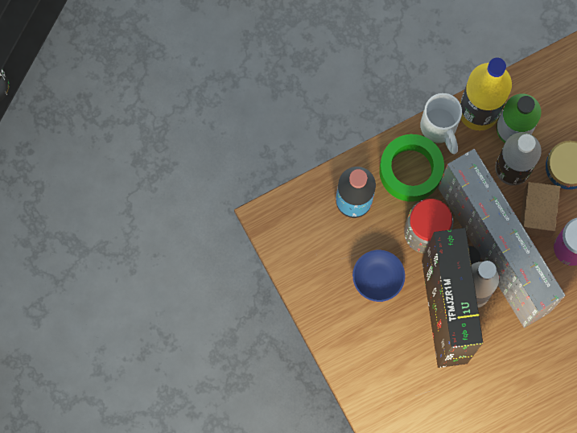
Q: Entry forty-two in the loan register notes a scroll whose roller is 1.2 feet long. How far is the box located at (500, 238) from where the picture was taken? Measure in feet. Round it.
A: 11 feet.
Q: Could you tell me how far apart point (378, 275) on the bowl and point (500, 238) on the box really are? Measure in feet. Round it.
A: 1 foot.
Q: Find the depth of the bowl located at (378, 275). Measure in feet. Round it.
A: 12 feet.
